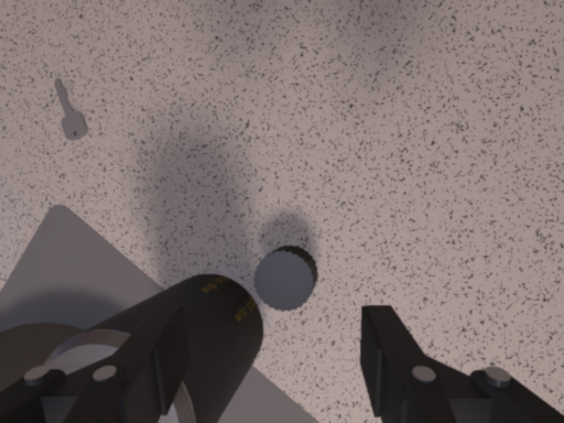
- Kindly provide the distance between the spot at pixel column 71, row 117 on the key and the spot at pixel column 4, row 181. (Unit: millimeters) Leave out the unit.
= 80
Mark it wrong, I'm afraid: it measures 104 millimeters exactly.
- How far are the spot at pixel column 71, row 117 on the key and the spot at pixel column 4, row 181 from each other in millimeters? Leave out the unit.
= 104
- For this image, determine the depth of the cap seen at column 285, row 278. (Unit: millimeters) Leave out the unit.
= 271
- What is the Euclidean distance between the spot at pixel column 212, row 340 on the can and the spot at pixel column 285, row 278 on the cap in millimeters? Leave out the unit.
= 76
